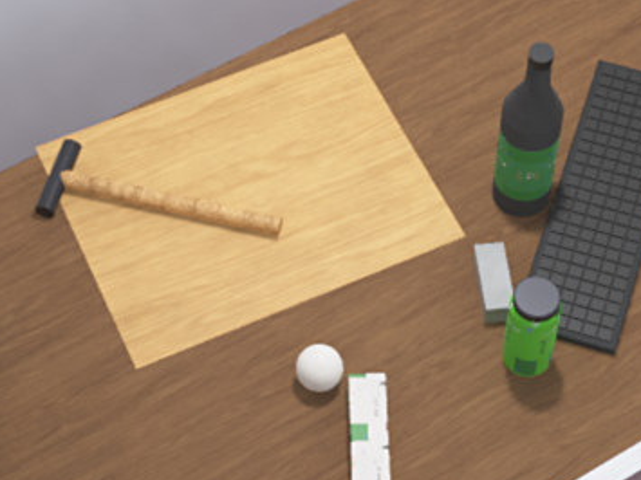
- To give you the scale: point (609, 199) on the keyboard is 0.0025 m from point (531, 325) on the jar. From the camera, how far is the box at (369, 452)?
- approx. 2.17 m
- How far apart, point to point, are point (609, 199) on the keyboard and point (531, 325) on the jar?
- It looks closer to 0.3 m, so I'd double-check that 0.0025 m.
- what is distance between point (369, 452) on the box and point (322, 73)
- approx. 0.59 m
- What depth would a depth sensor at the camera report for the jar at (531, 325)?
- approx. 2.15 m
